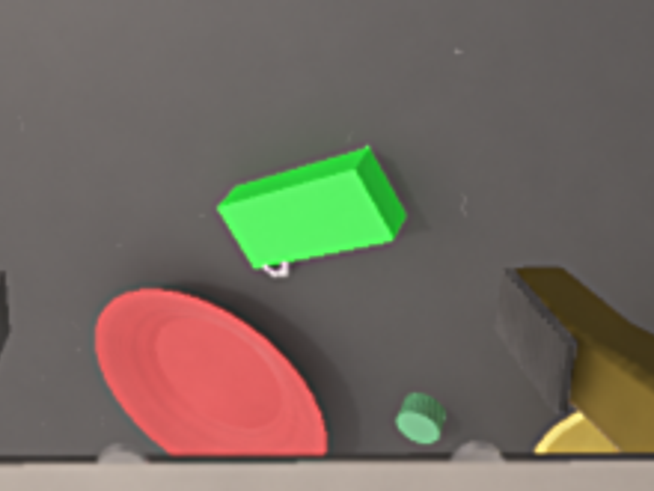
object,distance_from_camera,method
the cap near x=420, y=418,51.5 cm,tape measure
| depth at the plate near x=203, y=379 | 60.1 cm. |
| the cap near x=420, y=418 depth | 51.5 cm. |
